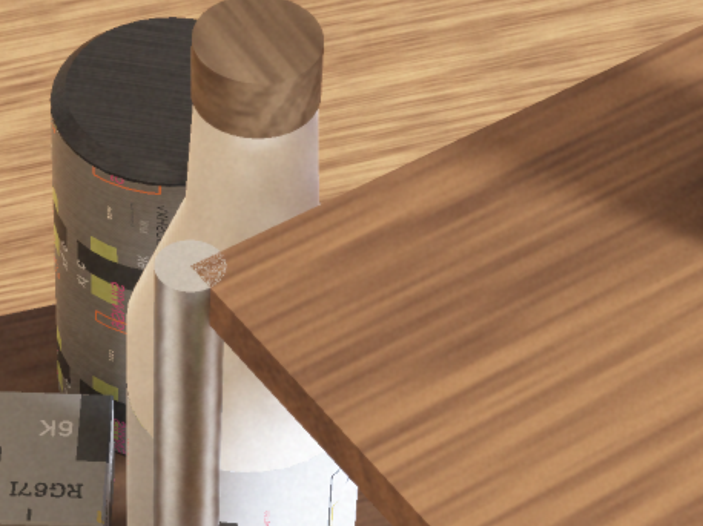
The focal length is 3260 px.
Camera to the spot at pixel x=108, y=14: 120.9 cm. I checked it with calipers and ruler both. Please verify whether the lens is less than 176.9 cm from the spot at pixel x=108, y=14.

yes

